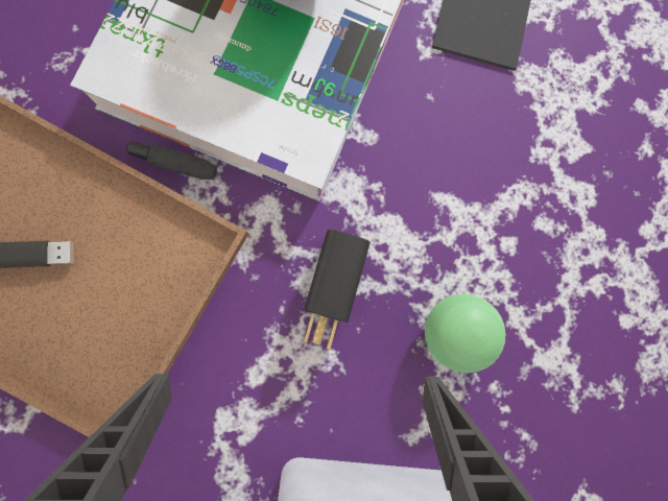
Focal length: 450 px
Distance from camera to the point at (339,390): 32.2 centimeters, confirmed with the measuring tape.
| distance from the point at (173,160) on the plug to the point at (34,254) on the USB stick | 11.1 centimeters. |
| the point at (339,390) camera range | 32.2 centimeters. |
